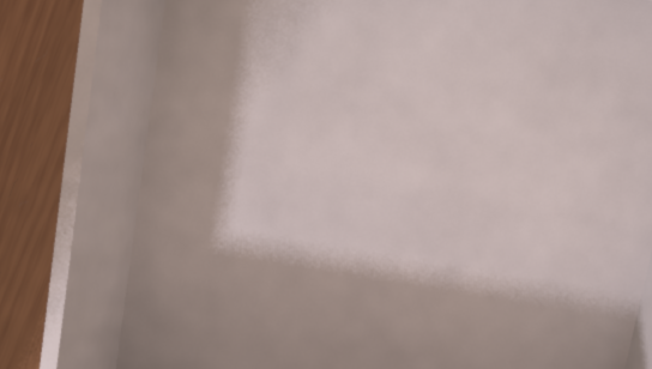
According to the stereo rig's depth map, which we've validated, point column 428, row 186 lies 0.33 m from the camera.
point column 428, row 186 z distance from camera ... 0.33 m
